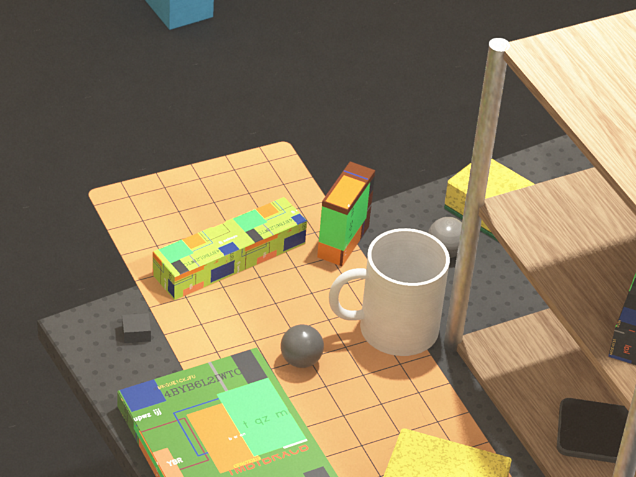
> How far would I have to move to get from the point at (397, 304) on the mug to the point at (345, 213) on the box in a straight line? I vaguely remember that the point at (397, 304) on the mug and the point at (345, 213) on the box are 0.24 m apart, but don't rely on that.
roughly 0.13 m
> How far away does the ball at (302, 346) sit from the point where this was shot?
1.92 m from the camera.
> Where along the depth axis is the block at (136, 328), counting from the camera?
Looks like 1.96 m.
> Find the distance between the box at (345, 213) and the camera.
Depth: 2.01 m.
